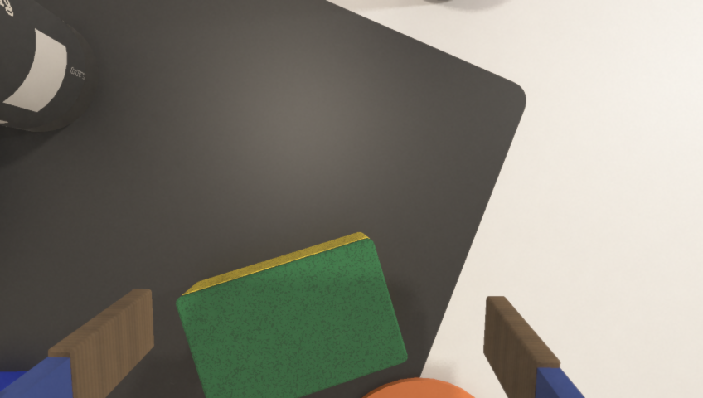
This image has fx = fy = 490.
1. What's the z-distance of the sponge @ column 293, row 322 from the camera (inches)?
The sponge @ column 293, row 322 is at a depth of 8.8 inches.
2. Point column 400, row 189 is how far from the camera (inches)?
Point column 400, row 189 sits 10.5 inches from the camera.
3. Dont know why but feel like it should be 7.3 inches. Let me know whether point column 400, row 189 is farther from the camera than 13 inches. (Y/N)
N.
